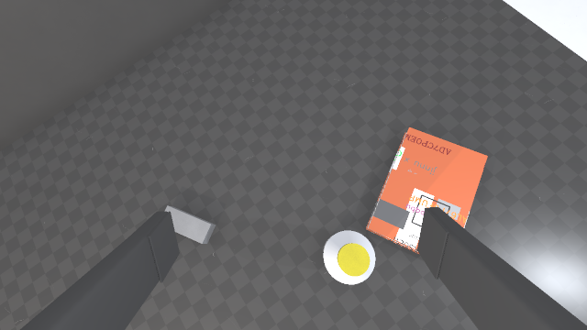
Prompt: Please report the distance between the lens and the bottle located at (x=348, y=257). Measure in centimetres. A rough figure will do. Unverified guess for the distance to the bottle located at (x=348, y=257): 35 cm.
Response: 25

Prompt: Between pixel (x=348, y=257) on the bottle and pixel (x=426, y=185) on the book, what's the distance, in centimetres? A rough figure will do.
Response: 21

